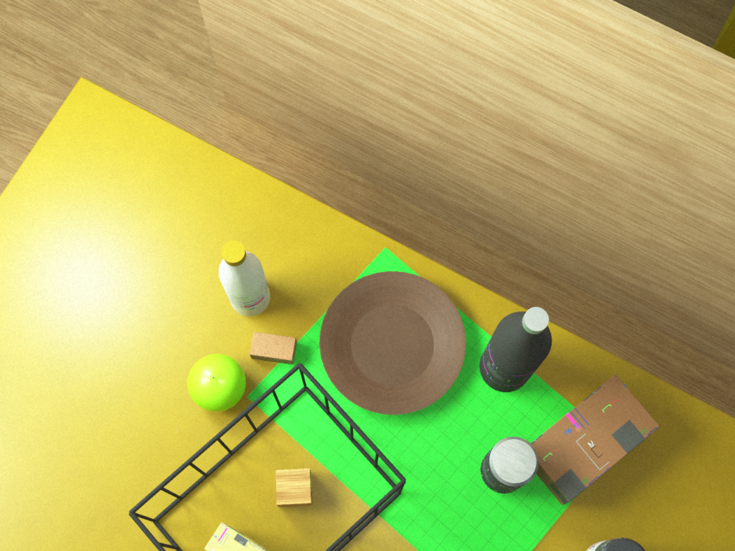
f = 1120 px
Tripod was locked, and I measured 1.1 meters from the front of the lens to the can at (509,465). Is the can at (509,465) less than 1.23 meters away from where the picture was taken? yep
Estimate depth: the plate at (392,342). roughly 1.22 meters
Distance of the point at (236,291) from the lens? roughly 1.13 meters
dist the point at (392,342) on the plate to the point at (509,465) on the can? roughly 0.2 meters
